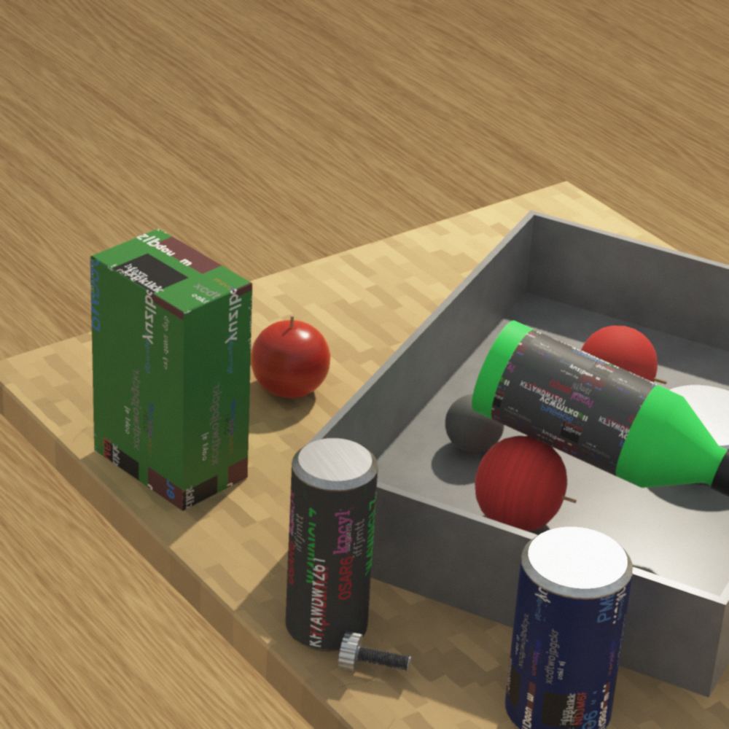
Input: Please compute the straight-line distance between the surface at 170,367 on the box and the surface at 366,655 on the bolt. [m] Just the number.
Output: 0.24
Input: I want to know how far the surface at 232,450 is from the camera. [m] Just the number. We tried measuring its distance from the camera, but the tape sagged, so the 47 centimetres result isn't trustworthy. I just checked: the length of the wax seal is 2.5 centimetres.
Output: 1.5
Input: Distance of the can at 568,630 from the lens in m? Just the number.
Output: 1.26
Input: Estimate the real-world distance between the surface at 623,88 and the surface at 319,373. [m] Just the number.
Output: 2.32
